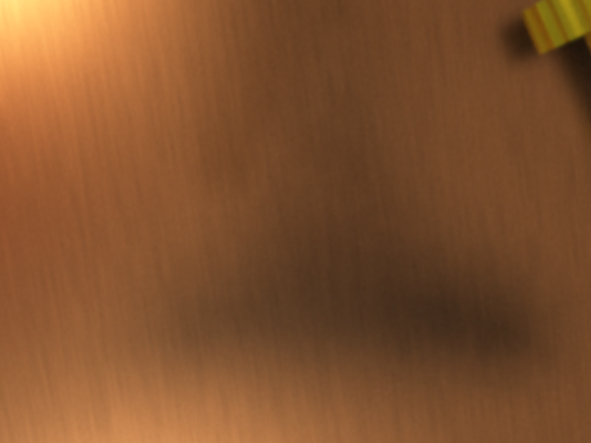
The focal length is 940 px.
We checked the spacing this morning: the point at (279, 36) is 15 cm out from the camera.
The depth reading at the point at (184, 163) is 15 cm.
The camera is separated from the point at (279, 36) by 15 cm.
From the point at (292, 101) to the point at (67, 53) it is 4 cm.
